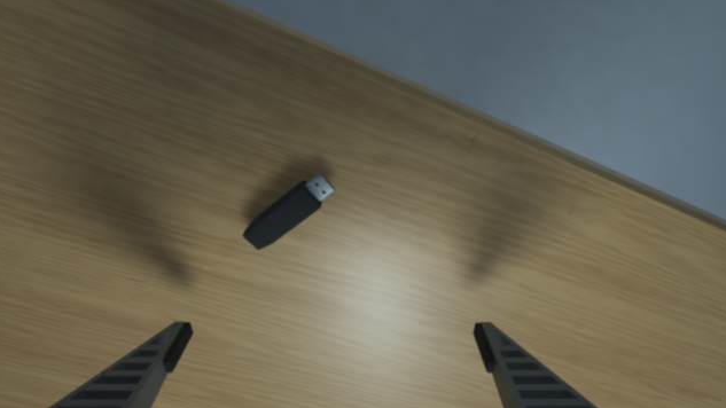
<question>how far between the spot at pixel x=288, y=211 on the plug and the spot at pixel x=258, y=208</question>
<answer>around 1.5 cm</answer>
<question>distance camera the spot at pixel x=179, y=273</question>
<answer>around 14.6 cm</answer>
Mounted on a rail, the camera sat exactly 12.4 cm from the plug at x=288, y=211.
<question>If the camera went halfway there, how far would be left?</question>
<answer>6.2 cm</answer>
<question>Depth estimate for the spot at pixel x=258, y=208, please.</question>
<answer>around 13.2 cm</answer>
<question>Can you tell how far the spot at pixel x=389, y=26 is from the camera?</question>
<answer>around 87.1 cm</answer>
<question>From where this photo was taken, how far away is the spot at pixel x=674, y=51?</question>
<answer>around 90.6 cm</answer>
